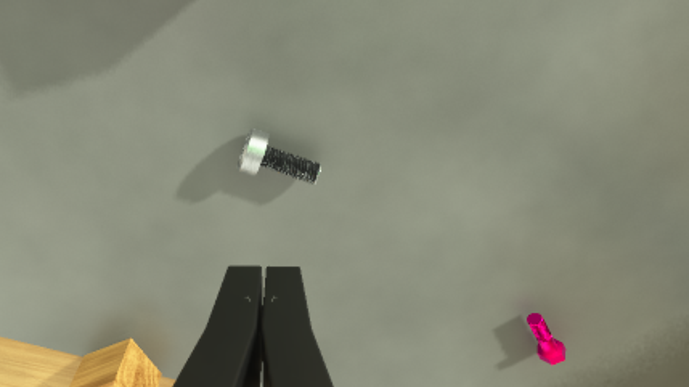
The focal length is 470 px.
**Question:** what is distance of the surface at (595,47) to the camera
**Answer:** about 20 centimeters

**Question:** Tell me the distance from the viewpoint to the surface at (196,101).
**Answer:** about 19 centimeters

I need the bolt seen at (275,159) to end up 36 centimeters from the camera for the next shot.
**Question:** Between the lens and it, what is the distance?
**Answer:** about 19 centimeters

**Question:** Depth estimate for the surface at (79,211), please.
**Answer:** about 21 centimeters

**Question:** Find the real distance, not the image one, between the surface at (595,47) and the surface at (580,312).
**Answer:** about 14 centimeters

